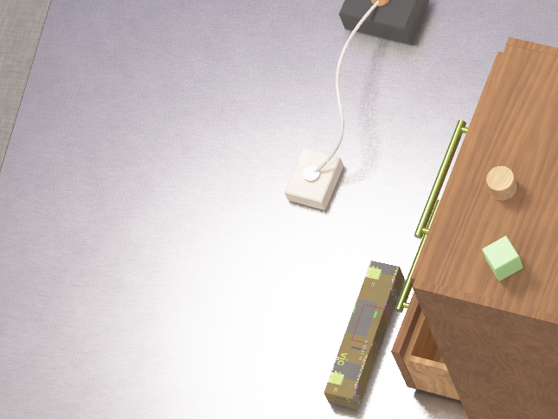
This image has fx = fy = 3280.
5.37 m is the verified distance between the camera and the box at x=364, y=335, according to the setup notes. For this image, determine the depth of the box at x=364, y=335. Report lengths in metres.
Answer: Based on your figure, 5.37 m.
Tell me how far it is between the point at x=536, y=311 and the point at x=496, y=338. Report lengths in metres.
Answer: Straight line: 0.14 m.
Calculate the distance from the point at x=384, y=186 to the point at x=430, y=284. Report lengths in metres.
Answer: 0.68 m
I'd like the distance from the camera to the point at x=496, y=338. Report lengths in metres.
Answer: It's 4.94 m away.
